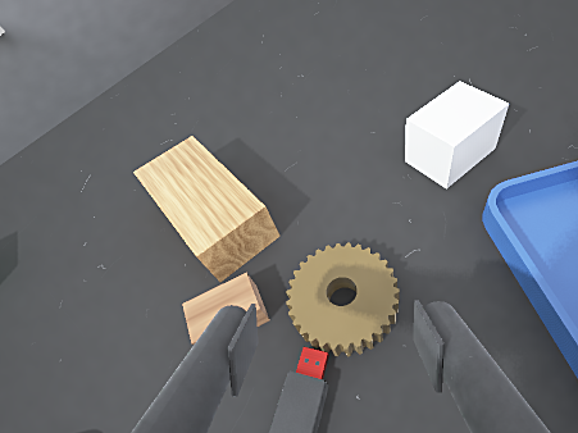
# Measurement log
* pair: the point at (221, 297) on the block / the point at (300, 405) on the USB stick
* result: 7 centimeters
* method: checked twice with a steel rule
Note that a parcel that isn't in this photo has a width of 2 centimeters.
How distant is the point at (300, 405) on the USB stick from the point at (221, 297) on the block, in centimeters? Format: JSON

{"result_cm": 7}

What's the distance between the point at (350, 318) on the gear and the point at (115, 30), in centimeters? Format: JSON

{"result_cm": 270}

